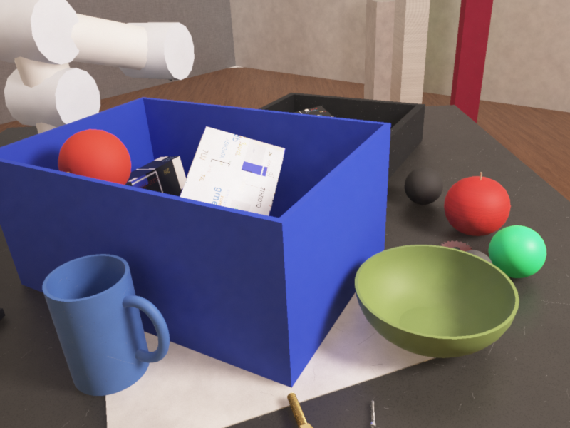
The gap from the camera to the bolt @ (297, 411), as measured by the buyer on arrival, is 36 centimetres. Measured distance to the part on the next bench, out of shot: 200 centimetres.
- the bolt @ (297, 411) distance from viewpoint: 36 centimetres
